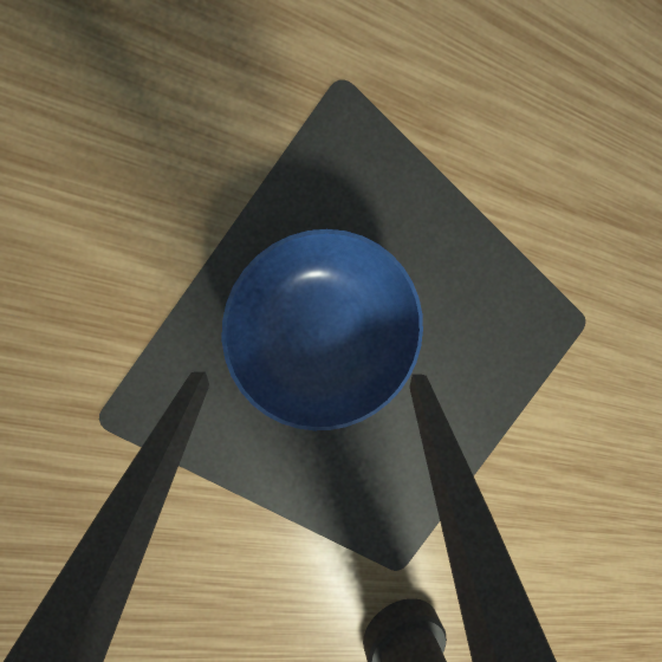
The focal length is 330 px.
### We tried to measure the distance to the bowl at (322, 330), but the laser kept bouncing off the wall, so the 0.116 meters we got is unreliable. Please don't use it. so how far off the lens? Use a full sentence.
The range from the camera to the bowl at (322, 330) is 0.279 meters.

